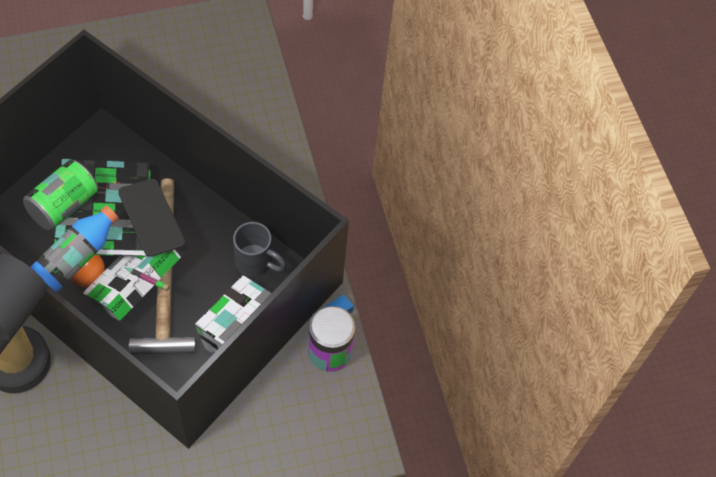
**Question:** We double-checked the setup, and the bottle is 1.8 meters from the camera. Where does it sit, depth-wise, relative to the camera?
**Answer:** 1.8 meters

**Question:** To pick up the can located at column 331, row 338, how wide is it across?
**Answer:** ~0.07 meters

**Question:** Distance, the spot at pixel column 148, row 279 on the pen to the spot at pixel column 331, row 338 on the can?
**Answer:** ~0.32 meters

